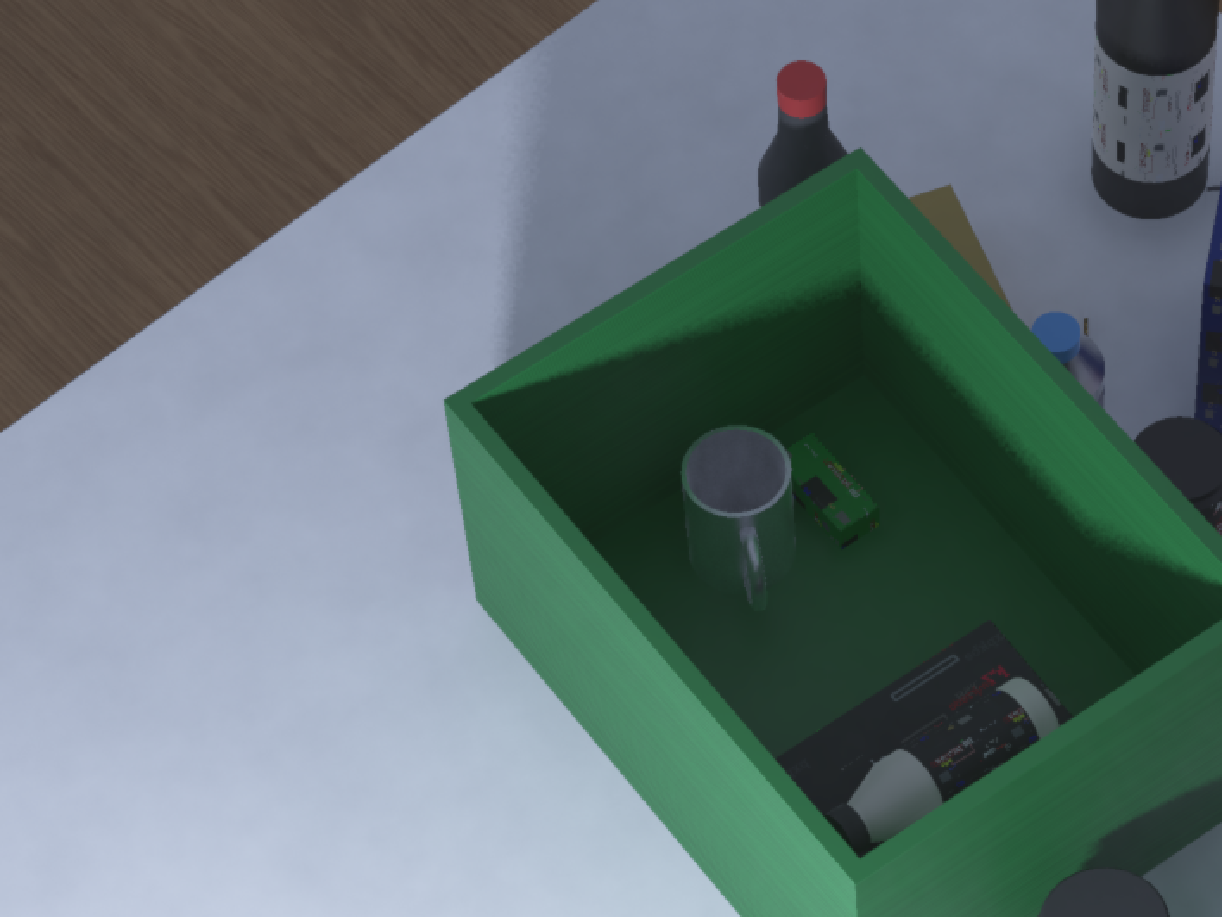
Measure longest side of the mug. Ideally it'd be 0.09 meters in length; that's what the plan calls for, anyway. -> 0.1 meters
